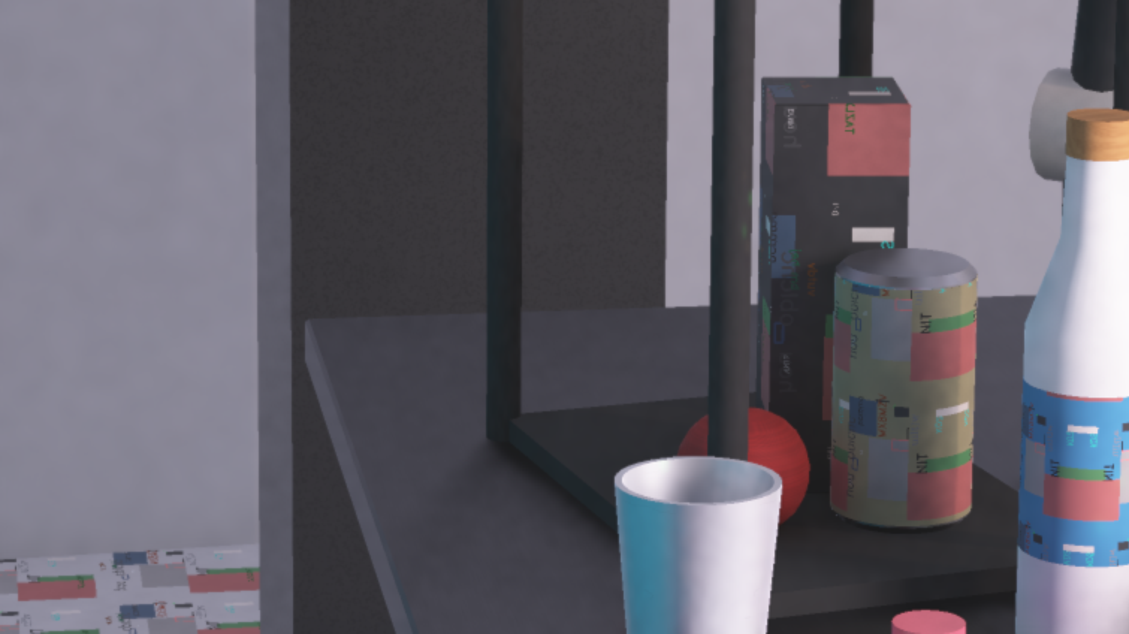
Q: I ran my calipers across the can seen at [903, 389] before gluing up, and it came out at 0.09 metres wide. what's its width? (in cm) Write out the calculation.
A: Actual span ≈ 9.0 cm, as given
So the width is 9.0 cm.
